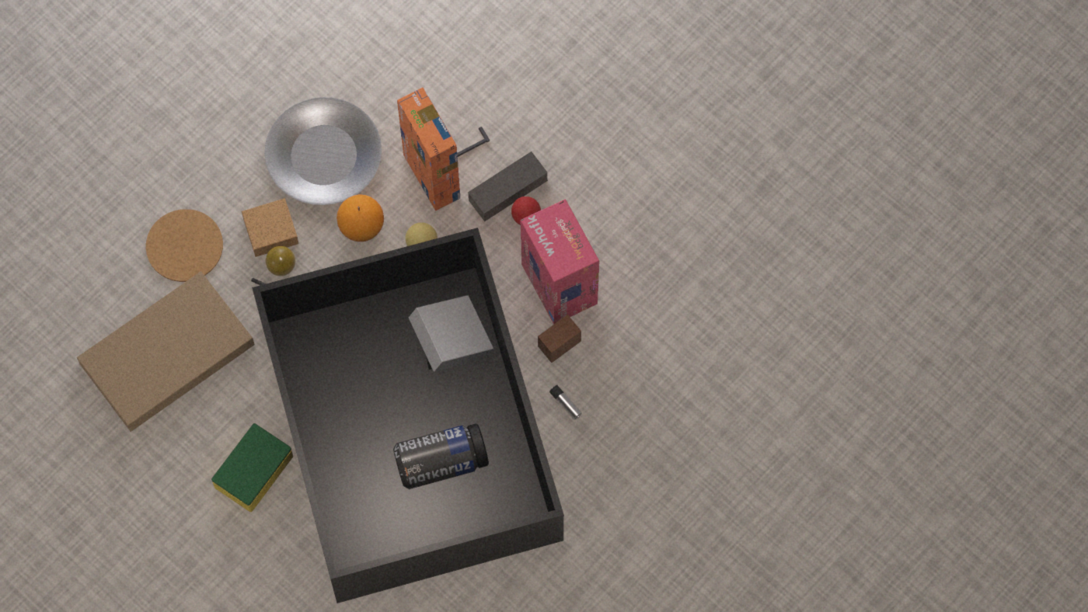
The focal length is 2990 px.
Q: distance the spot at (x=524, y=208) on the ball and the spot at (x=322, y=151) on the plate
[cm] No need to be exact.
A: About 29 centimeters
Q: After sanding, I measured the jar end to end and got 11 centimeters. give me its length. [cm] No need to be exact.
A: 11 centimeters
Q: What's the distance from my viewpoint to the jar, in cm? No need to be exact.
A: About 368 centimeters
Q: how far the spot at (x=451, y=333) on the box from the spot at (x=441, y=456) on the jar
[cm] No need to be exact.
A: About 16 centimeters
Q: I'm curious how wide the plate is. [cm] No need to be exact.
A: About 15 centimeters
